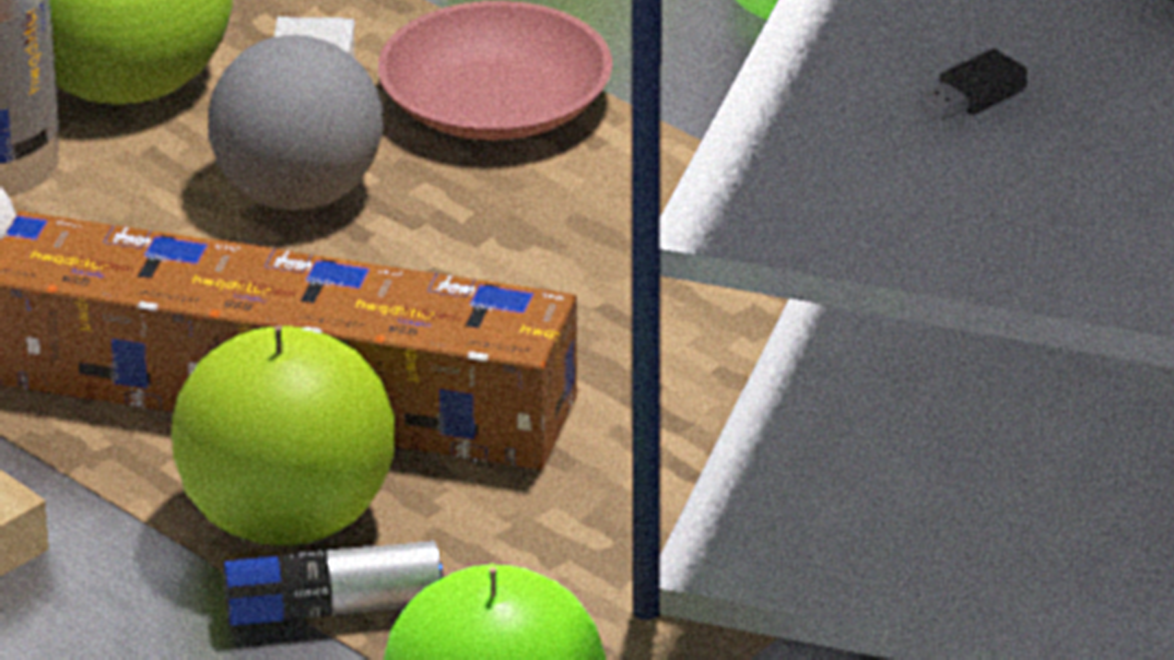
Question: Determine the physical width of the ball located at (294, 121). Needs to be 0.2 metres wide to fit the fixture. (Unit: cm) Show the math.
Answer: Depth ≈ 204.6 cm
Edges: (208, 122), (381, 122)
Apparent size = 381 - 208 = 173 px
Focal length ≈ 5680 px
Physical size = depth * apparent size / focal length = 204.6 * 173 / 5680 = 6.2 cm
